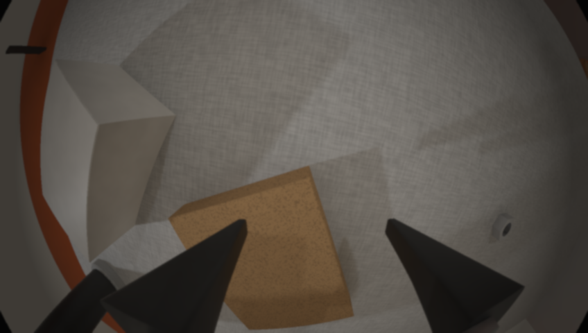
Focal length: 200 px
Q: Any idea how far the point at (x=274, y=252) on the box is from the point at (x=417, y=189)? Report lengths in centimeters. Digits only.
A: 13.4
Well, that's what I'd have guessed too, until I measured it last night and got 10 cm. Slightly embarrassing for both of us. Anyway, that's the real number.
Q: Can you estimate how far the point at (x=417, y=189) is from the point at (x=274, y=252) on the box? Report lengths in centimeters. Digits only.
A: 10
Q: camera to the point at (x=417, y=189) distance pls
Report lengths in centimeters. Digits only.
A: 11.9
